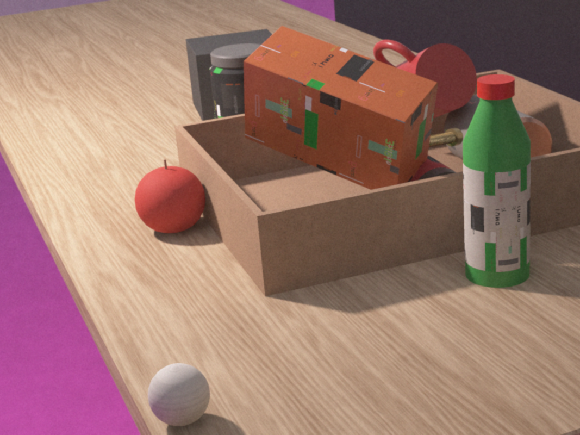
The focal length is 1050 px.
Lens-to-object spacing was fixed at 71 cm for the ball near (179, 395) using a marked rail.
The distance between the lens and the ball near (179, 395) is 71 cm.
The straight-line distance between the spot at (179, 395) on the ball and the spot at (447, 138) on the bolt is 49.5 cm.
